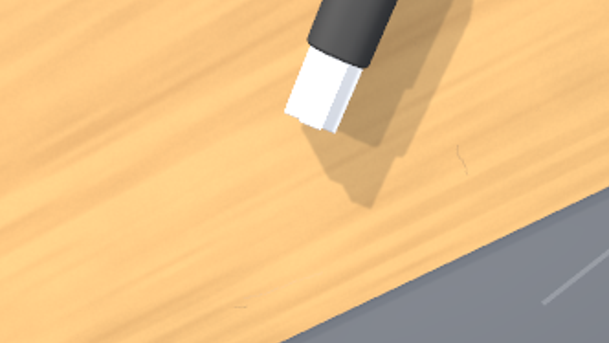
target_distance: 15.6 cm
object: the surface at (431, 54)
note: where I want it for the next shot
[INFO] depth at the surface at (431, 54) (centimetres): 13.8
